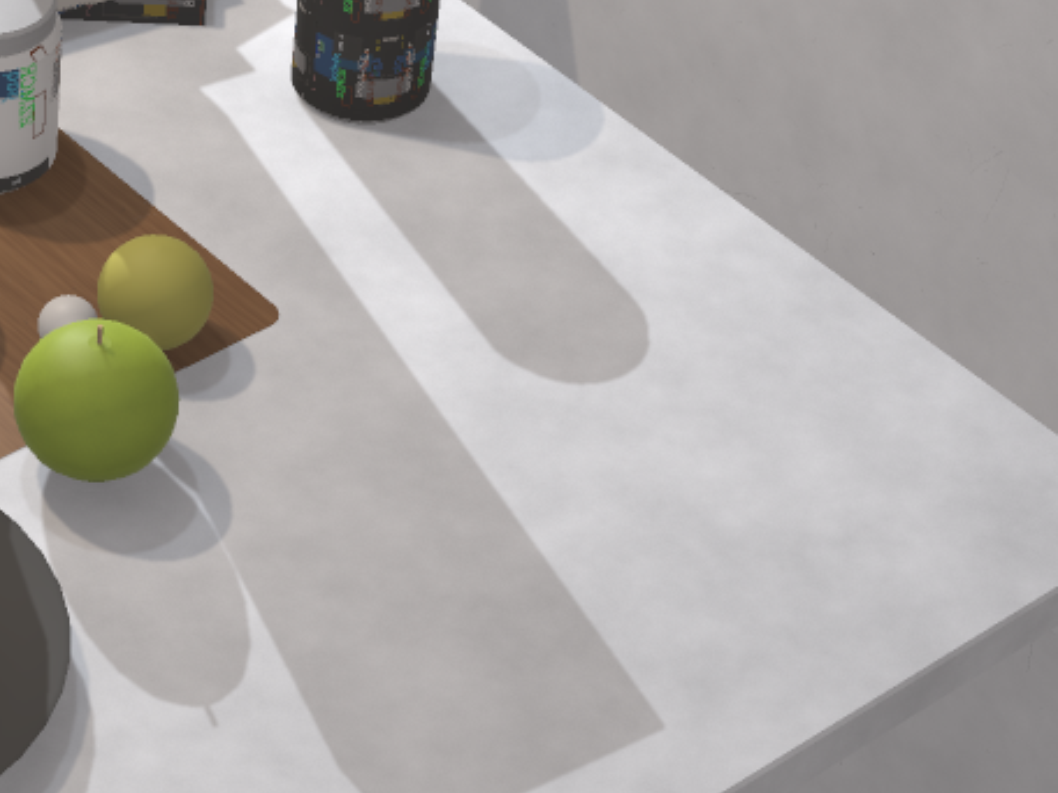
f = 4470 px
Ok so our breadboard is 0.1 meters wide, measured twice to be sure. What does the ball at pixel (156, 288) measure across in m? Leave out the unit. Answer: 0.05
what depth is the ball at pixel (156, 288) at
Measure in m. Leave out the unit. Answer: 2.15
